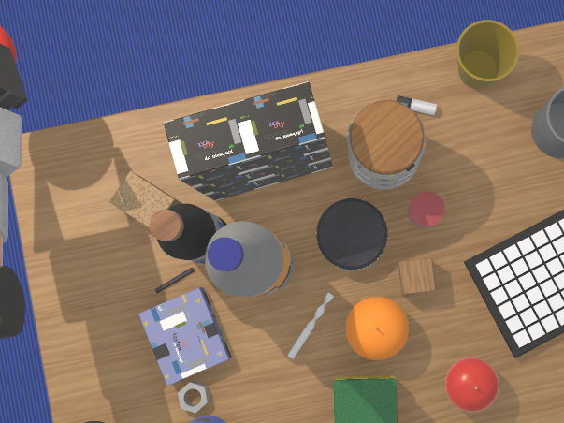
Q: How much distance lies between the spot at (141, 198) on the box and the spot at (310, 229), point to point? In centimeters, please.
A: 20.4 centimeters
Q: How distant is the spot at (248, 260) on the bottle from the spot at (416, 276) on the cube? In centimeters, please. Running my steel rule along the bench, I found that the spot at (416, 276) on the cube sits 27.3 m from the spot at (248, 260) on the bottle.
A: It looks closer to 27.3 centimeters, so I'd double-check that 27.3 m.
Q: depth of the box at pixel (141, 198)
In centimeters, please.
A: 106.9 centimeters
